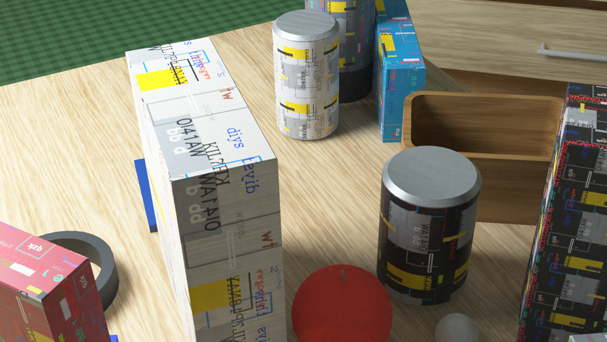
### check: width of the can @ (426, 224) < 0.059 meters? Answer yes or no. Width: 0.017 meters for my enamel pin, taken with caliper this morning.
no

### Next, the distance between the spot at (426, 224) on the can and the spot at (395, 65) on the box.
0.236 meters

